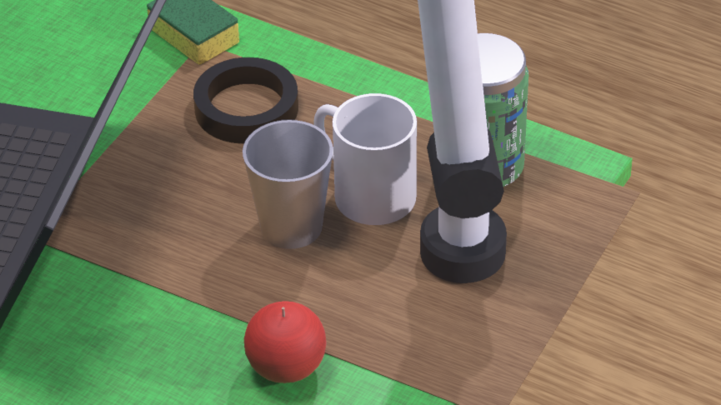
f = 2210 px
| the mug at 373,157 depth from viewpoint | 2.06 m |
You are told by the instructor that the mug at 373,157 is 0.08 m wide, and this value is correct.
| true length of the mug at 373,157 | 0.12 m |
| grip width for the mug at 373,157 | 0.08 m |
